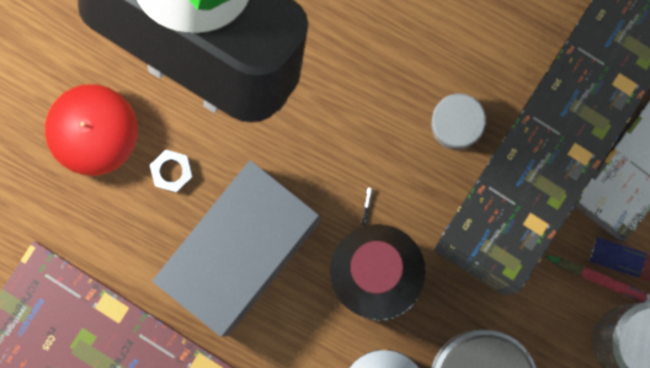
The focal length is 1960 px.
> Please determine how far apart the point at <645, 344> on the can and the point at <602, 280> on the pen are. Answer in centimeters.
13.4 cm
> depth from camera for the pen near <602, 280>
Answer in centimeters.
135.1 cm
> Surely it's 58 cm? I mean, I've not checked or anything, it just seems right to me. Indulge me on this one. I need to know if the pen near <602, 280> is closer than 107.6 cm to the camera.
no
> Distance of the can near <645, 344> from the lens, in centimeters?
122.1 cm
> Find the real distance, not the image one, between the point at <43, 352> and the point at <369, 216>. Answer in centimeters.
24.3 cm
